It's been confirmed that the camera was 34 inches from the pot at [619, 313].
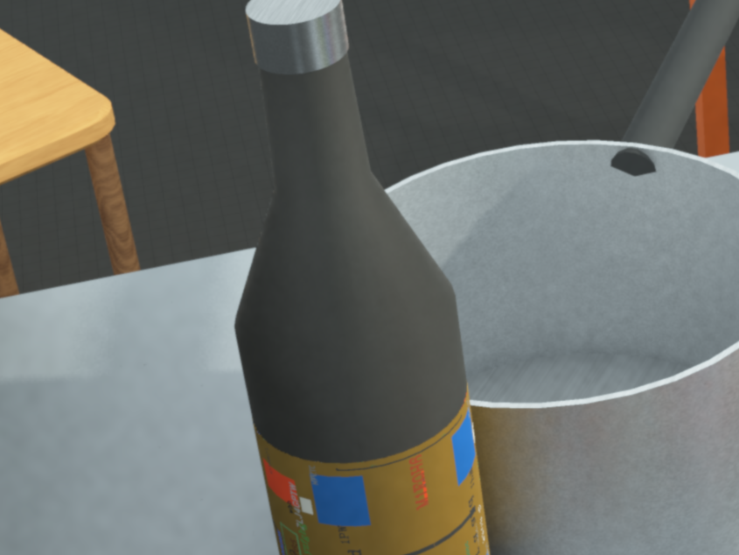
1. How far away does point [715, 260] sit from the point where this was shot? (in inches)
about 32.3 inches
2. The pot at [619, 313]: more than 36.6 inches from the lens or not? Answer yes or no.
no
